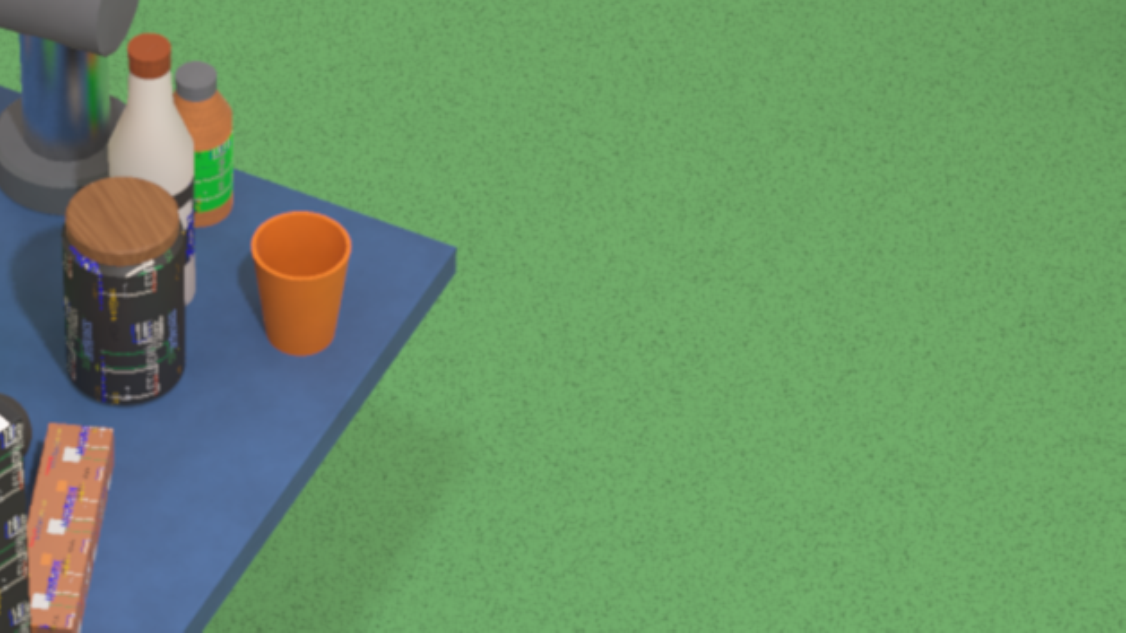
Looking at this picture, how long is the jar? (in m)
around 0.16 metres

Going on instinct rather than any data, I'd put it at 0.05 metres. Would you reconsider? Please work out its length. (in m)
It comes to about 0.16 metres.

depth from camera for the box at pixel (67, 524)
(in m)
That's 3.12 metres.

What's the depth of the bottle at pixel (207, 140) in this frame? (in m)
The bottle at pixel (207, 140) sits about 3.34 metres away.

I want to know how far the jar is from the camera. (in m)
That's 3.18 metres.

